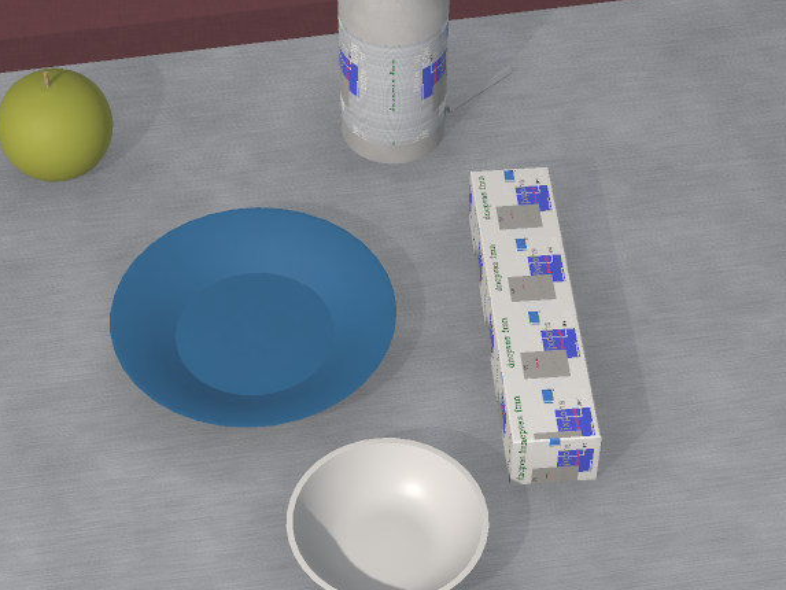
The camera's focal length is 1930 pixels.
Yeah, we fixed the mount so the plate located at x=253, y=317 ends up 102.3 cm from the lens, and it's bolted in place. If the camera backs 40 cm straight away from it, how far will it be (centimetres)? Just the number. 142.3
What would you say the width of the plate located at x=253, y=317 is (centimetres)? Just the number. 14.8
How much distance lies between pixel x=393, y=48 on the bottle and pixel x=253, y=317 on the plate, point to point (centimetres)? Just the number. 16.3
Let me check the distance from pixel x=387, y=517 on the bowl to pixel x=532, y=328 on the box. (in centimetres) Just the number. 12.2
